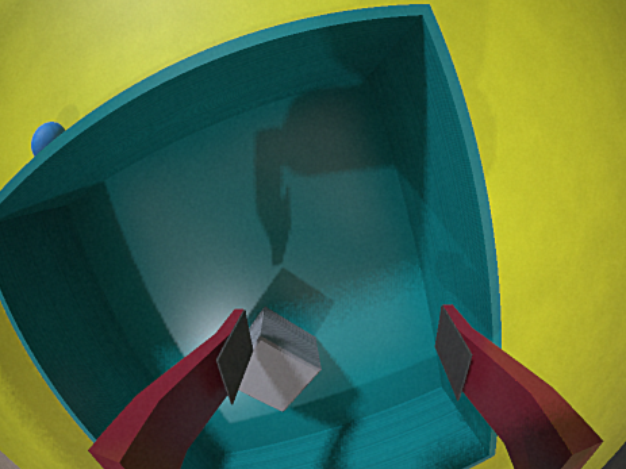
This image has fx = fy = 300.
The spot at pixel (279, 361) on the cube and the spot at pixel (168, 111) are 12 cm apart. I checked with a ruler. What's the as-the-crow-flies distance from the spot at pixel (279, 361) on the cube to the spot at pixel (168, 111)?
12 cm
